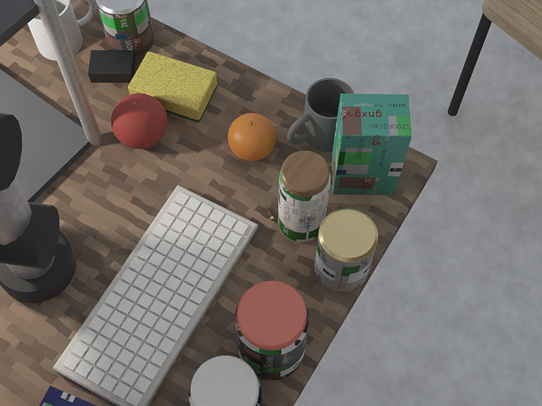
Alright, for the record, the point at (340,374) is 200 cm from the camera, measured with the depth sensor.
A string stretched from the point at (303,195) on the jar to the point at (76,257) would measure 34 cm.
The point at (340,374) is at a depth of 200 cm.
